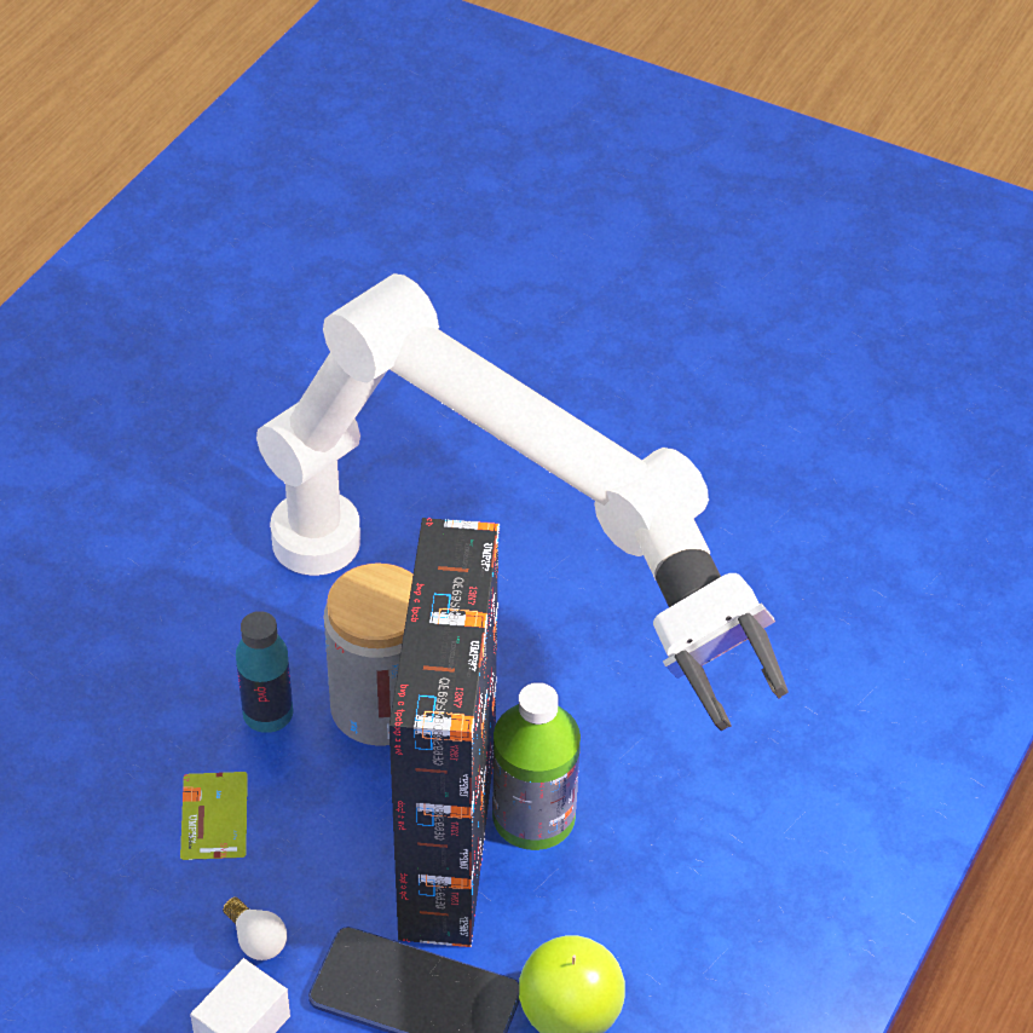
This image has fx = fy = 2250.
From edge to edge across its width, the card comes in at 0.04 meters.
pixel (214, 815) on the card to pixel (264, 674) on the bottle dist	0.09 meters
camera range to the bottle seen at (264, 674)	1.4 meters
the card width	0.04 meters
